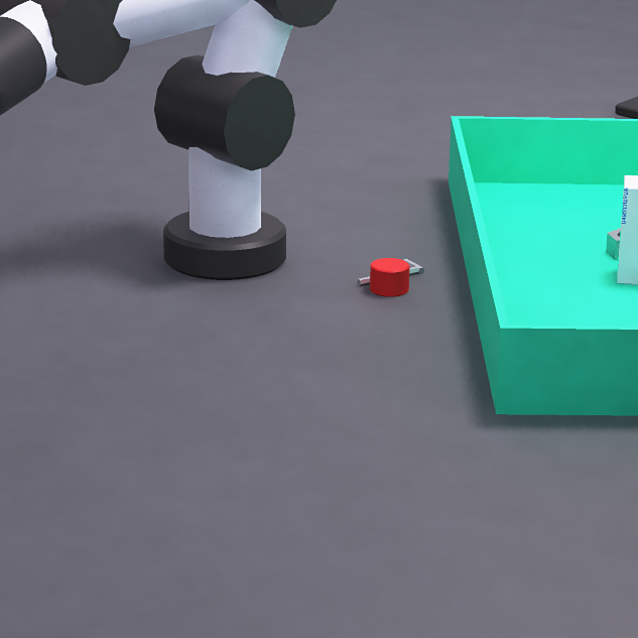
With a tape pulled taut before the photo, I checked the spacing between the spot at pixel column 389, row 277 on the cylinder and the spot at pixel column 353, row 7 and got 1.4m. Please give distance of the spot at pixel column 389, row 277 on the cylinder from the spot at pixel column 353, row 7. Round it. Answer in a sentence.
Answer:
The spot at pixel column 389, row 277 on the cylinder and the spot at pixel column 353, row 7 are 1.4m apart.
